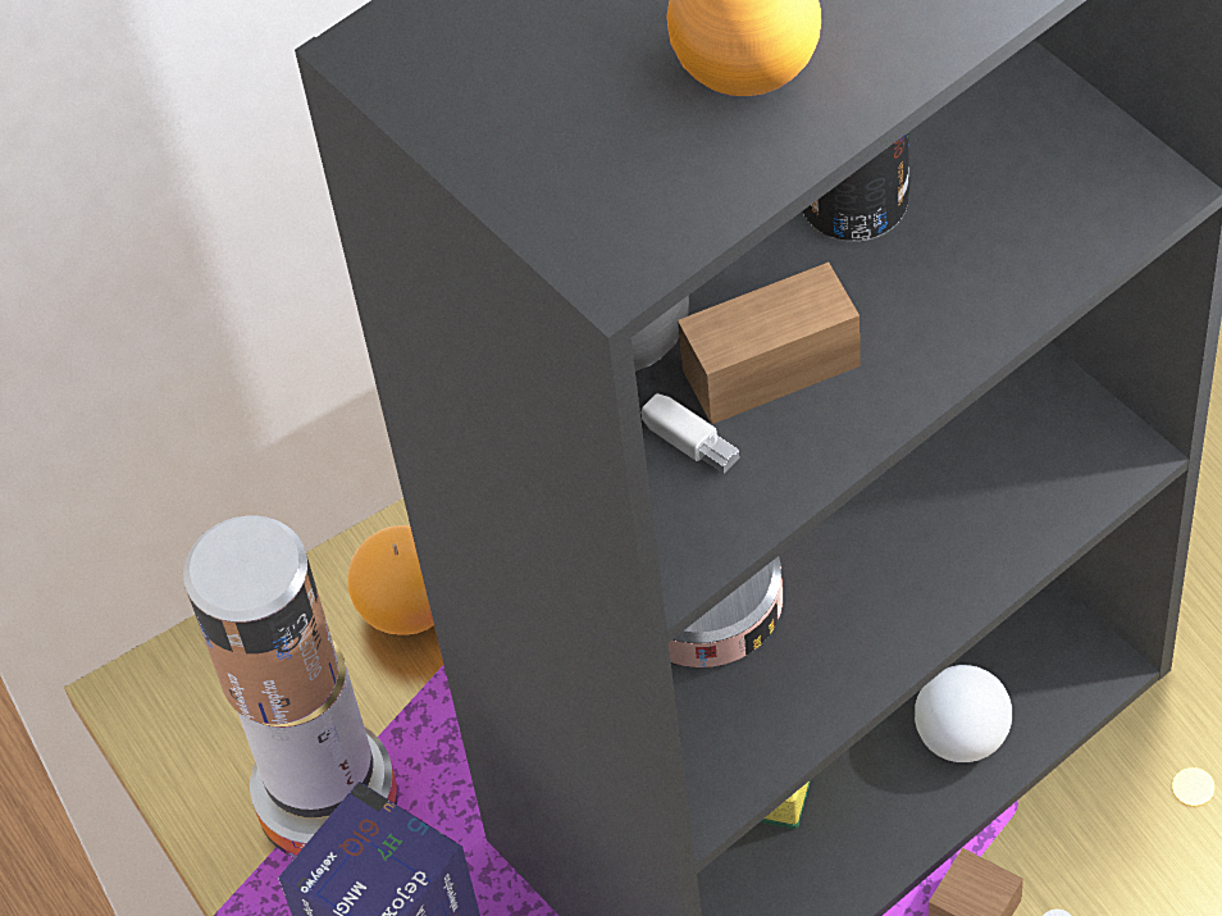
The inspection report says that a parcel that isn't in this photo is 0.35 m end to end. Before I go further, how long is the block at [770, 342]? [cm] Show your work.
Depth ≈ 150.4 cm
Endpoints: (685, 375), (854, 310)
Apparent size = √((854 - 685)² + (375 - 310)²) = 181 px
Focal length ≈ 3250 px
Physical size = depth · apparent size / focal length = 150.4 · 181 / 3250 = 8.4 cm
